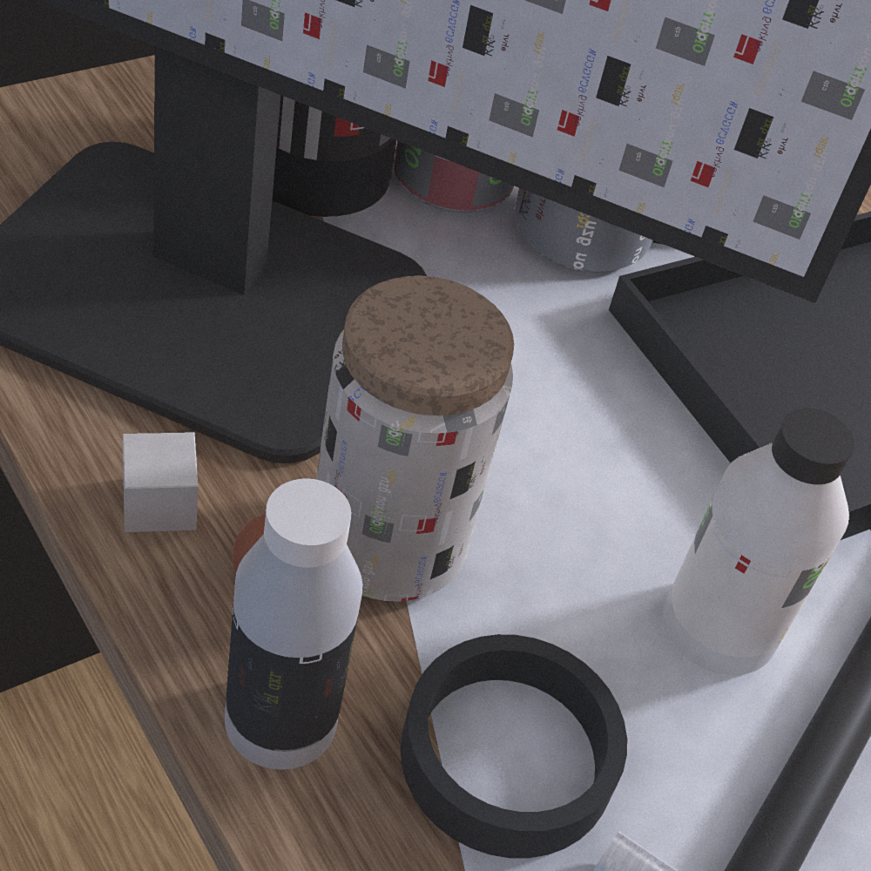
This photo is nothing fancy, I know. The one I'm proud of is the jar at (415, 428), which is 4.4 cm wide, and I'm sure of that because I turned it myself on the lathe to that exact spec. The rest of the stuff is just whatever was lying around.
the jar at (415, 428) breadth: 4.4 cm
